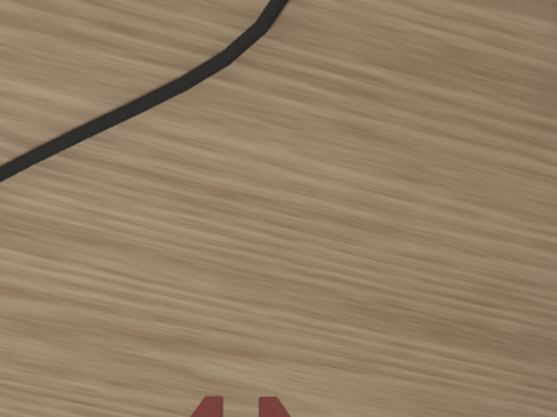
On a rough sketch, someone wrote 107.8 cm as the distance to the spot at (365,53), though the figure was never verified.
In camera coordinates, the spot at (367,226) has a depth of 20.7 cm.
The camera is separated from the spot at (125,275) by 21.5 cm.
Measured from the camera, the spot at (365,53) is 18.1 cm away.
